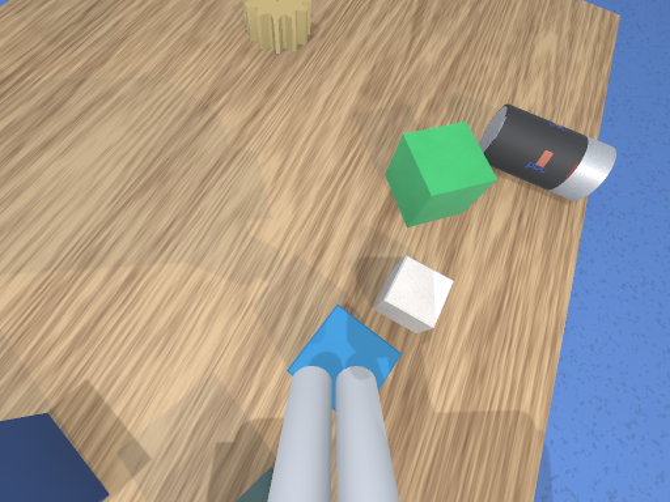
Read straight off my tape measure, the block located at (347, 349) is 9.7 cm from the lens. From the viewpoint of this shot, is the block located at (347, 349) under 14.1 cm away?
yes

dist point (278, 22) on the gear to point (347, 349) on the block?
around 15.5 cm

